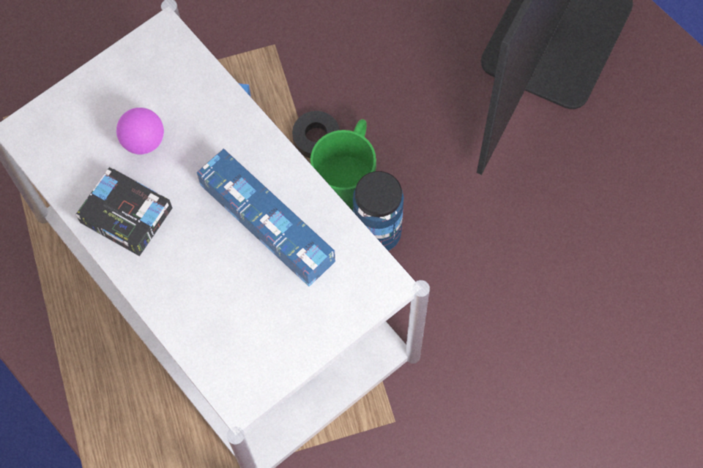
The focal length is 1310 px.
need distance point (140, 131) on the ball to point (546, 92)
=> 0.66 m.
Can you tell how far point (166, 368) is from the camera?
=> 1.78 m.
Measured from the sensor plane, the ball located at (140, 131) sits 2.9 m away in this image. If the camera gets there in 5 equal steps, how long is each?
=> 0.58 m.
